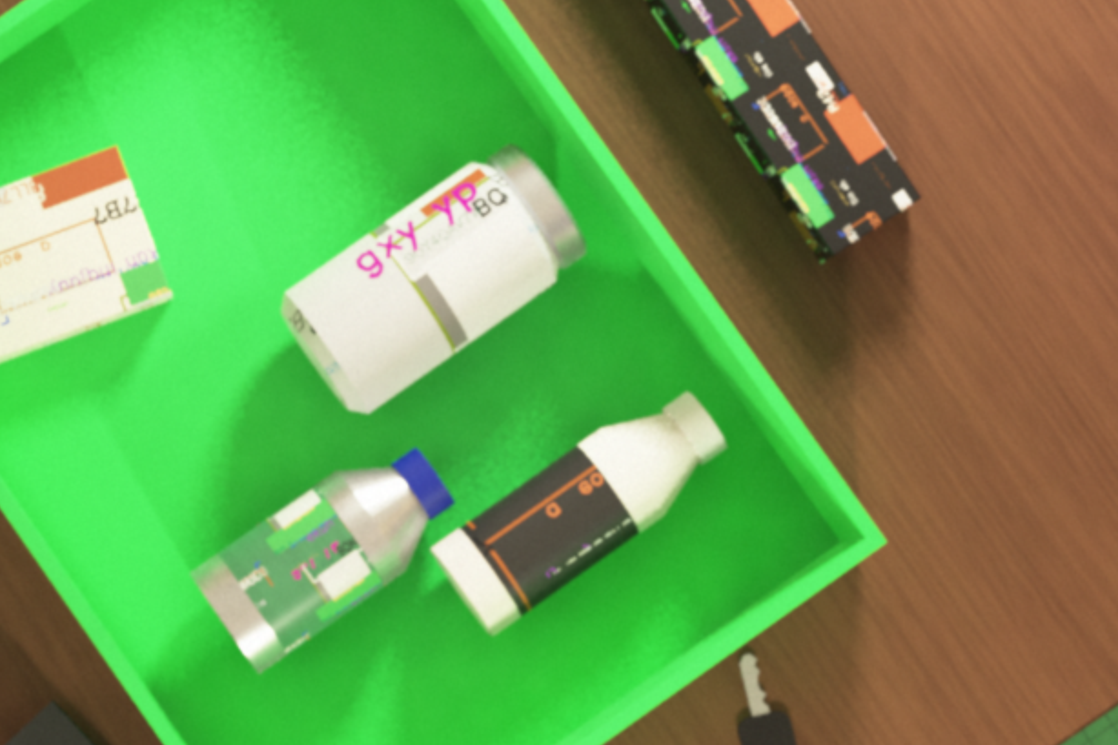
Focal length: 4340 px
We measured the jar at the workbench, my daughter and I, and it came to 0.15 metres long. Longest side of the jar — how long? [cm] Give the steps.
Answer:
Physical size ≈ 15.0 cm (as stated)
Answer: 15.0 cm
